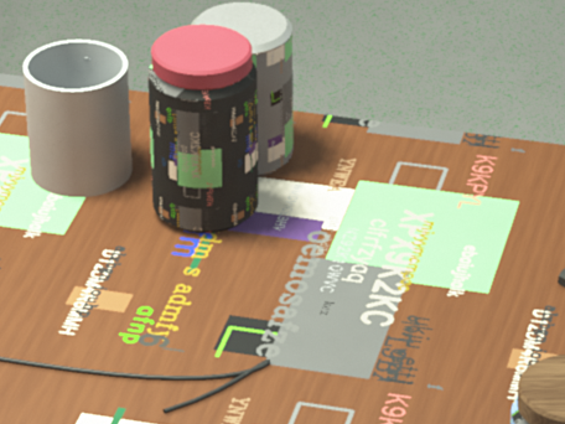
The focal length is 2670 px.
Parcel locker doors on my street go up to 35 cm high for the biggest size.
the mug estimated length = 12 cm
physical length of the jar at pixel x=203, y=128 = 15 cm
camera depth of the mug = 189 cm
